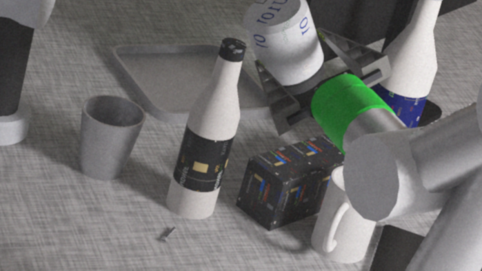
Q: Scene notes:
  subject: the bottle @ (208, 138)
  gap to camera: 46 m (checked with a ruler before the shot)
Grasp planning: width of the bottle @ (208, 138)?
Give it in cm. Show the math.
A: 46 m can't be right, so I'll go by the picture.
Distance from the camera: about 156.9 cm
Edge pixels: (186, 121), (234, 135)
Size in the image = sqrt((234 - 186)^2 + (135 - 121)^2) = 50 px
Focal length: about 1310 px
Physical size = distance from the camera * size in the image / focal length = 156.9 * 50 / 1310 = 6.0 cm
